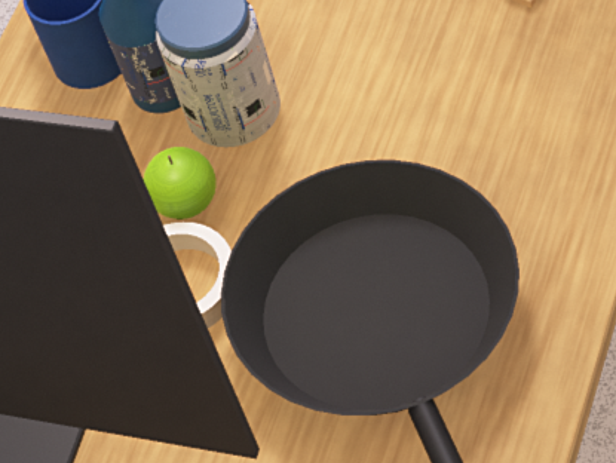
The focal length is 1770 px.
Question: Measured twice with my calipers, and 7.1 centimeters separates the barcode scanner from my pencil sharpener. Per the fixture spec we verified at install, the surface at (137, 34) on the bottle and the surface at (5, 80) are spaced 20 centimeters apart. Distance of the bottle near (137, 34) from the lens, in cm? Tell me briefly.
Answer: Depth: 150.7 centimeters.

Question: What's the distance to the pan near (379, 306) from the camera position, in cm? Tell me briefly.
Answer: 143.7 centimeters.

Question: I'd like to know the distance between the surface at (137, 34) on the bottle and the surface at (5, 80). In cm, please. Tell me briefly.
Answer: Straight line: 20 centimeters.

